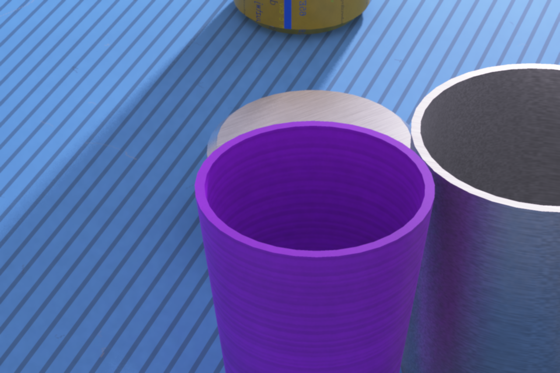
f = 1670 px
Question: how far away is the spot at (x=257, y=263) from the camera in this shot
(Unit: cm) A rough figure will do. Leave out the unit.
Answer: 49

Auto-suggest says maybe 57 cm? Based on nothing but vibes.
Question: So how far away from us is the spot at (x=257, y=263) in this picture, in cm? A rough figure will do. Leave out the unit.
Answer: 49

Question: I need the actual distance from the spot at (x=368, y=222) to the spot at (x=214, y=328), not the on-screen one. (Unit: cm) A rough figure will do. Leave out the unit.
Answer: 9

